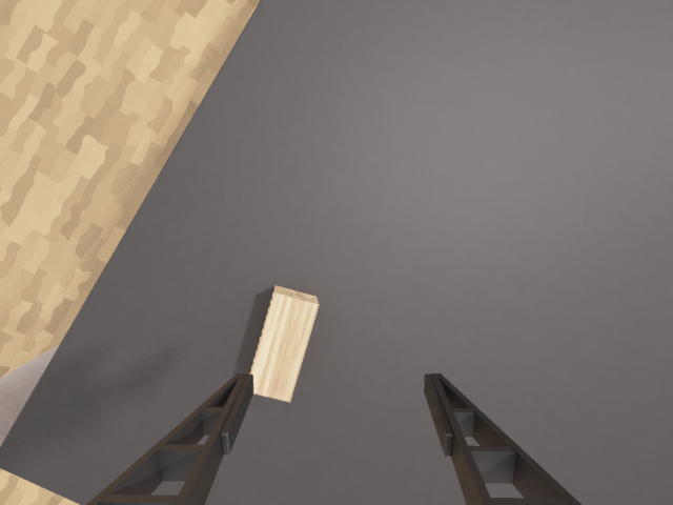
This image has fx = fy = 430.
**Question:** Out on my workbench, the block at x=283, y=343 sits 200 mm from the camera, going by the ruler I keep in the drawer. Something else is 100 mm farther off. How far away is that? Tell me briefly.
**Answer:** That would be 300 mm.

